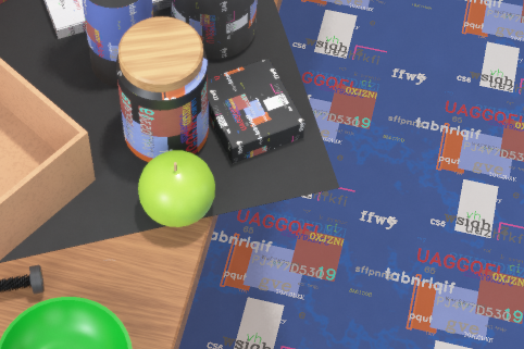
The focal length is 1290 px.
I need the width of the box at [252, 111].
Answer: 74 mm
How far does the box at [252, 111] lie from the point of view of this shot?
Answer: 1129 mm
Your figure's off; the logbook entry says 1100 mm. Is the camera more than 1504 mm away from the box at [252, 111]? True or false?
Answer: False
